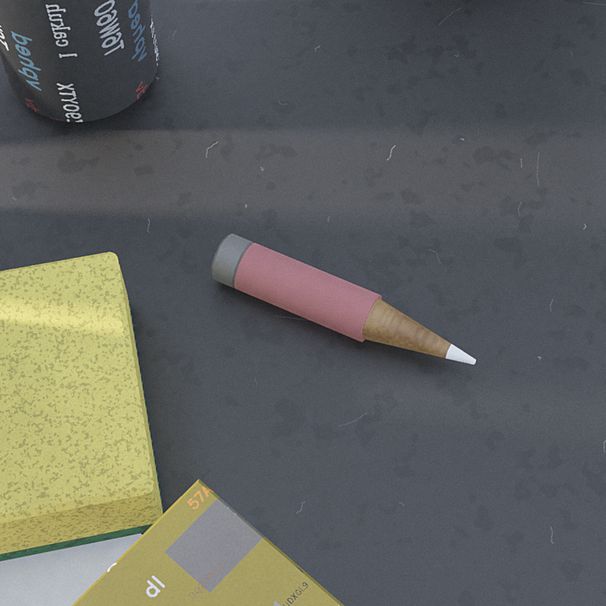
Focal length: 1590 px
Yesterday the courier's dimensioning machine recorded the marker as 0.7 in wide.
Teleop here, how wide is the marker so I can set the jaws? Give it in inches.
0.7

